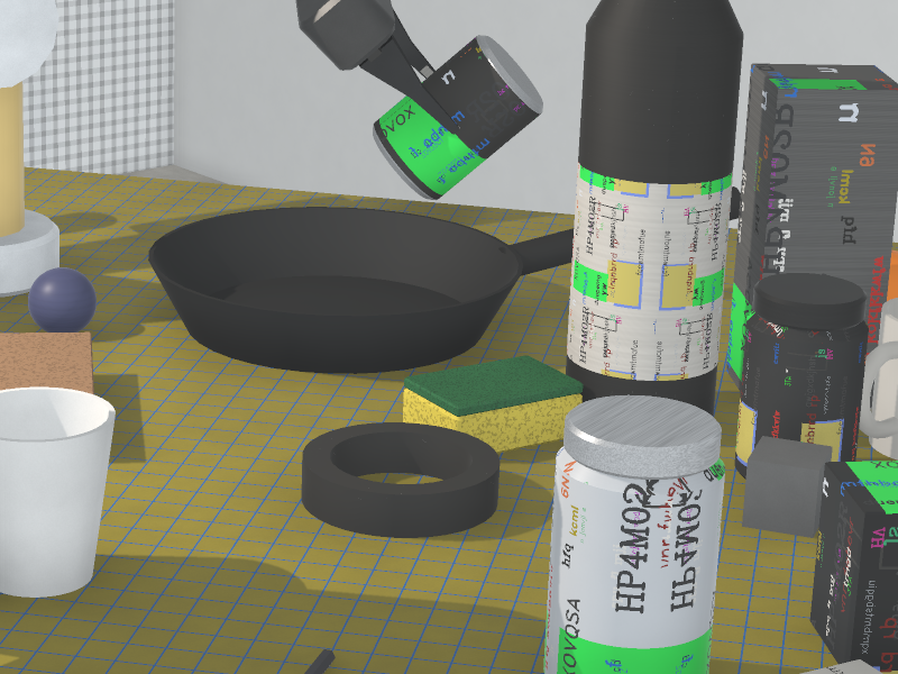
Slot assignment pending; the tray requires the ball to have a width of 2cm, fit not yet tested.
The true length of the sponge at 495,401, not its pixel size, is 9.9cm.
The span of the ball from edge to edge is 4.1cm.
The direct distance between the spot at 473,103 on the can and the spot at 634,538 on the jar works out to 77.5cm.
